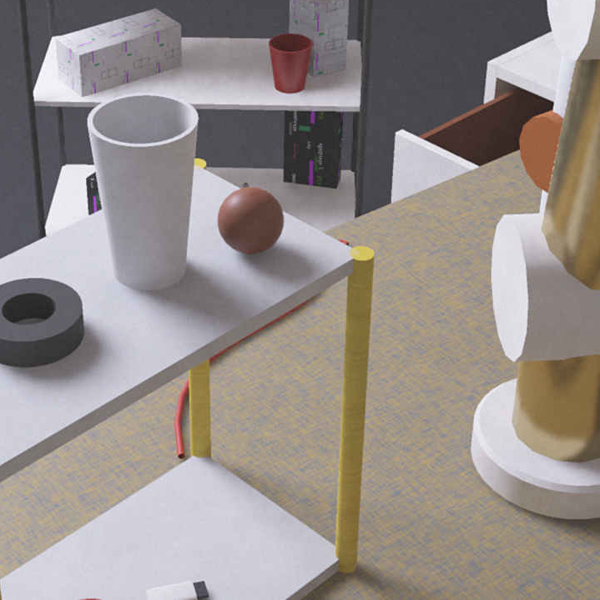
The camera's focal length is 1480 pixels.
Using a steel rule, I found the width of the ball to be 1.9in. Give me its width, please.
1.9in
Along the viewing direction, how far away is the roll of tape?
around 38.8in
